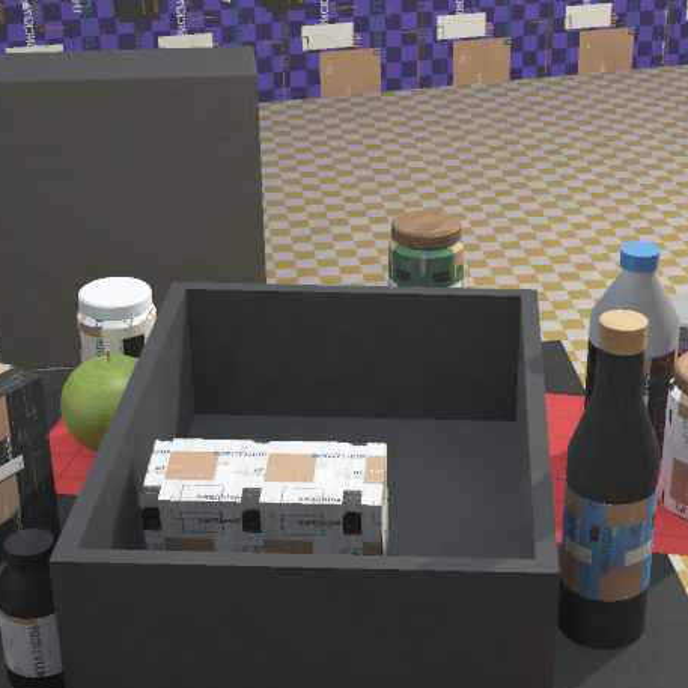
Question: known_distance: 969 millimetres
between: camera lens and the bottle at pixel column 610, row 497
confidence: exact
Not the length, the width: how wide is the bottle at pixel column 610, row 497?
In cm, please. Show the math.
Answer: Distance = 96.9 cm (your figure)
Edge pixels: (566, 476), (656, 483)
Size in the image = √((656 - 566)² + (483 - 476)²) = 90 px
Focal length ≈ 1510 px
Real size = distance × size in the image / focal length = 96.9 × 90 / 1510 = 5.8 cm
